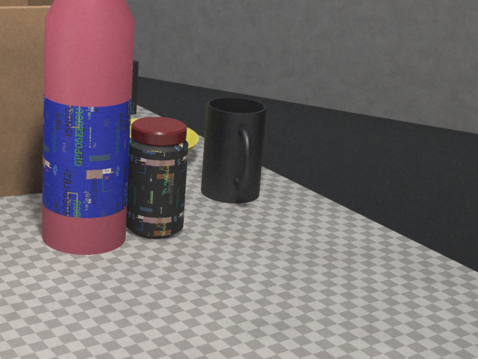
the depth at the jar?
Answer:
I'd estimate 35.6 inches.
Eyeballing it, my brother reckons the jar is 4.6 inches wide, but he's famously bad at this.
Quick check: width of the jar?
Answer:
Around 2.4 inches across.
